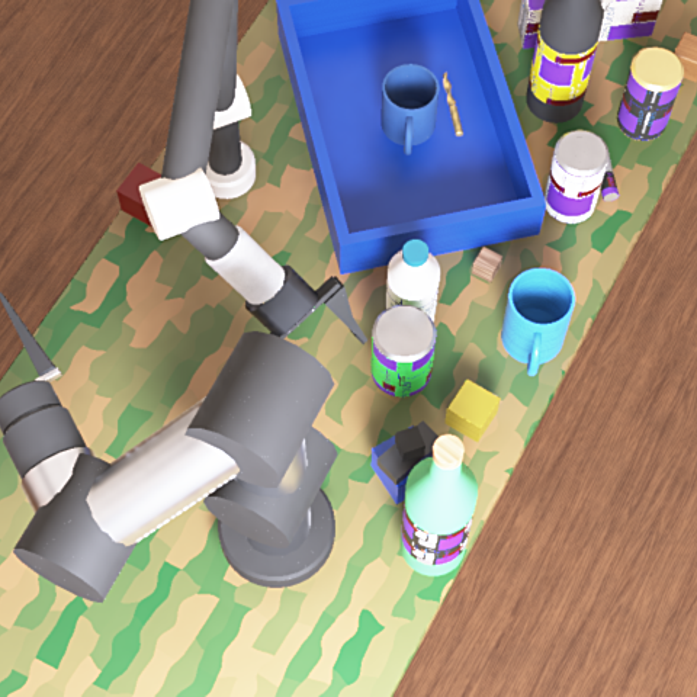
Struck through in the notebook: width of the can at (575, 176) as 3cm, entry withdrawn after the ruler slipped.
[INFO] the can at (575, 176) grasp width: 6cm
